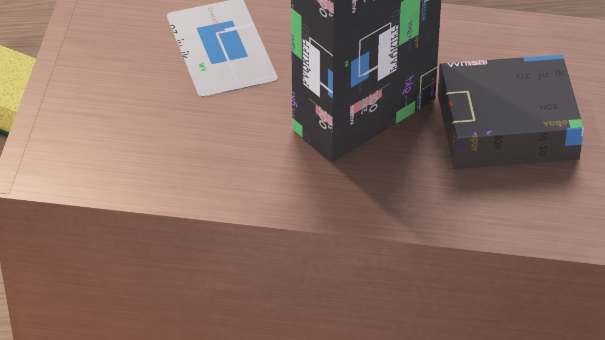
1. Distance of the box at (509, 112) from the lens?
128 centimeters or so.
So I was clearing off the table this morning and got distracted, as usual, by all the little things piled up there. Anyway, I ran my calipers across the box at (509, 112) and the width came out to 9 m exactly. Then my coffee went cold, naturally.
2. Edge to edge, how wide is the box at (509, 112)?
It looks closer to 9 centimeters, so I'd double-check that 9 m.
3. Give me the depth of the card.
136 centimeters or so.
